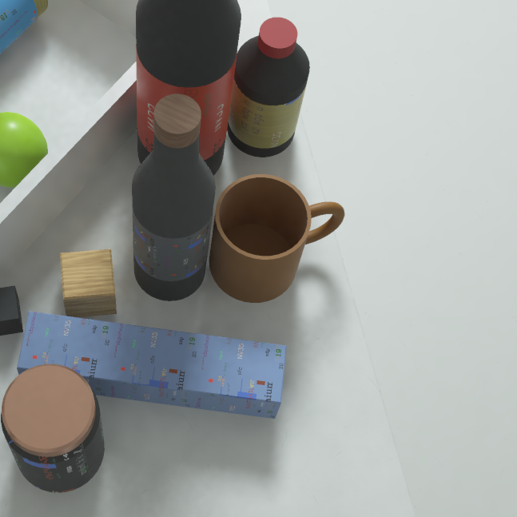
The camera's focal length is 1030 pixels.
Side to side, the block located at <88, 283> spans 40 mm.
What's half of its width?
That comes to 20 mm.
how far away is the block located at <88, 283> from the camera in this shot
Depth: 813 mm.
